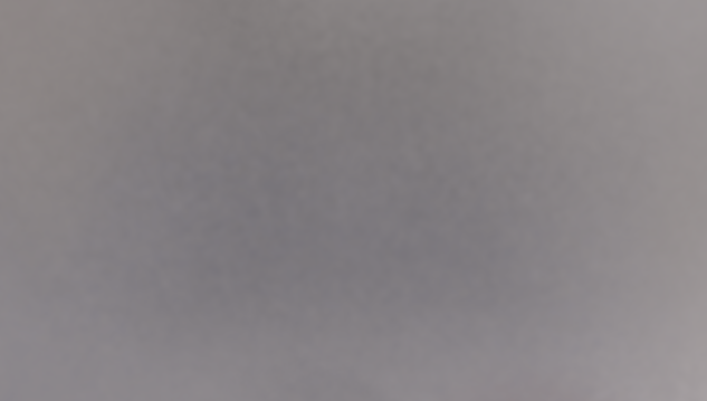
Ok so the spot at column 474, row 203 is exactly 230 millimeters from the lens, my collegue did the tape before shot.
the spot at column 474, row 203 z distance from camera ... 230 millimeters.
